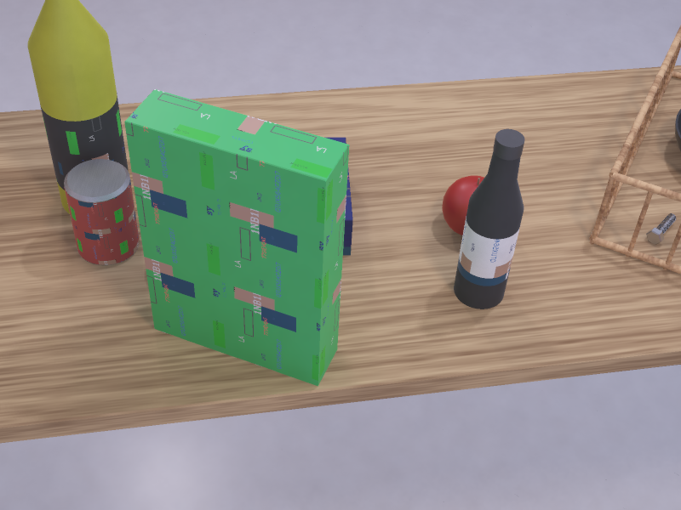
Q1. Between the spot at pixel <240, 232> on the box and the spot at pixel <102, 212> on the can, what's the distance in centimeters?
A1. 24.3 cm

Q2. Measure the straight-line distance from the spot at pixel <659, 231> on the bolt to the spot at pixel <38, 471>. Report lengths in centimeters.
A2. 136.6 cm

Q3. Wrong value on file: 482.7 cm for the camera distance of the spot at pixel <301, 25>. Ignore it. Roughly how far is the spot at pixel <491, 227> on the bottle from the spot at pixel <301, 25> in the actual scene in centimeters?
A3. 228.8 cm

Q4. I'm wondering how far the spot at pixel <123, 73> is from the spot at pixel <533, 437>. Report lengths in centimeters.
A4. 166.4 cm

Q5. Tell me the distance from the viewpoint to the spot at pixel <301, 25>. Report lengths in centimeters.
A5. 322.1 cm

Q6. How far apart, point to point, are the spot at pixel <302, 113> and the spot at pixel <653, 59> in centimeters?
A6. 208.4 cm

